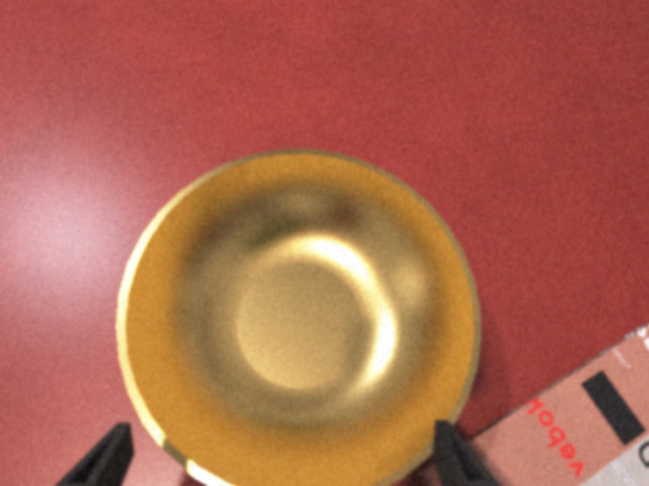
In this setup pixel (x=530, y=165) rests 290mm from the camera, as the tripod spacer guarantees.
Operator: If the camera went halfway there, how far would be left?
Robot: 145mm
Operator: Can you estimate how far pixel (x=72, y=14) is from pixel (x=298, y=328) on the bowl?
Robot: 245mm
